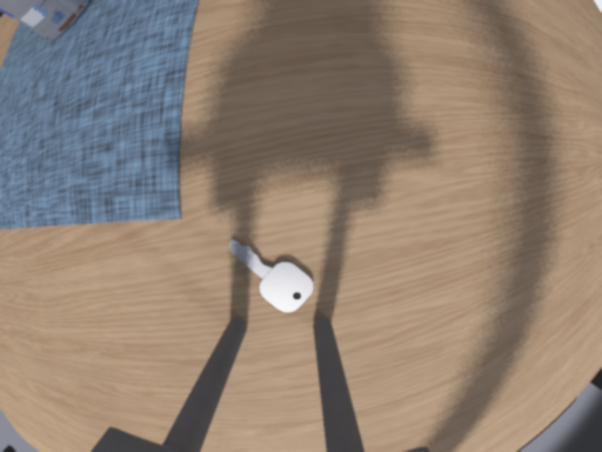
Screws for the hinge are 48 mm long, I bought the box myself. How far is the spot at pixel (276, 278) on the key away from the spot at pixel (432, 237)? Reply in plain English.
73 mm

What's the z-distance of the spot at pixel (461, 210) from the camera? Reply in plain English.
102 mm or so.

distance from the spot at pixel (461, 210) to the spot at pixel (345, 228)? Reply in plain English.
My estimate is 61 mm.

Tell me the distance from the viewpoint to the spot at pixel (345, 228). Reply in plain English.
It's 101 mm away.

